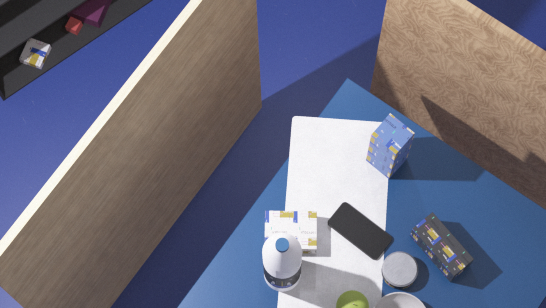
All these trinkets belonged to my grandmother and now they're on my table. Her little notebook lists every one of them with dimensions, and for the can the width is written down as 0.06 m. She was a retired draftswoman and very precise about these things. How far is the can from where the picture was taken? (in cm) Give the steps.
Actual size ≈ 6.0 cm (your figure)
Edges: (383, 262), (416, 278)
Size in pixels = √((416 - 383)² + (278 - 262)²) = 37 px
Focal length ≈ 1310 px
Depth = focal length · actual size / size in pixels = 1310 · 6.0 / 37 = 212.4 cm
